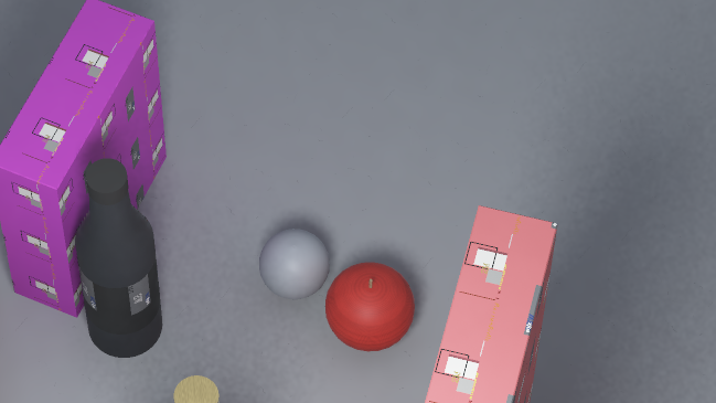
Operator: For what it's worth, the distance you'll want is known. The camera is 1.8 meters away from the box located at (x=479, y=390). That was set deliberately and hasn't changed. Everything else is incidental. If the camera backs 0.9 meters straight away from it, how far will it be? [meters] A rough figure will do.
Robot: 2.7 meters
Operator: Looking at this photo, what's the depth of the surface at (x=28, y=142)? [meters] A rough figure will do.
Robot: Roughly 2 meters
